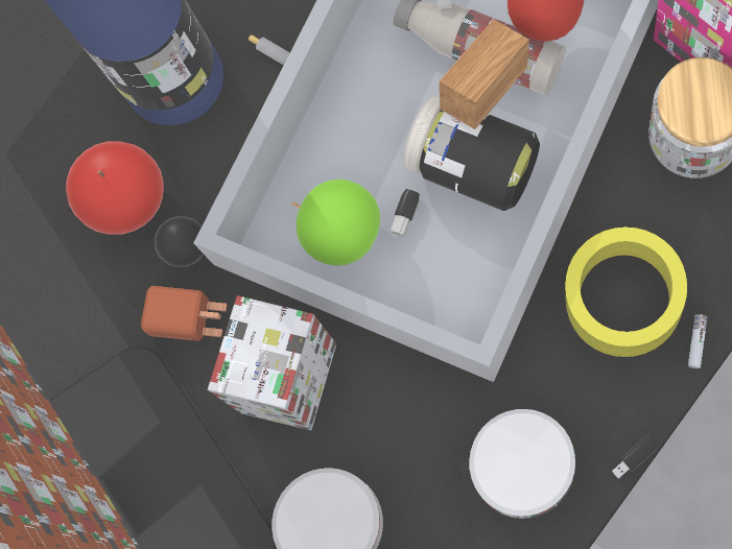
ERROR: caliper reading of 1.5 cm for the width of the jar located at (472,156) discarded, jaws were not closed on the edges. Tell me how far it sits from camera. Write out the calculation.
True size ≈ 6.5 cm
Edges: (455, 190), (484, 118)
Apparent size = √((484 − 455)² + (190 − 118)²) = 78 px
Focal length ≈ 1550 px
Depth = focal length × true size ÷ apparent size = 1550 × 6.5 ÷ 78 = 129.2 cm
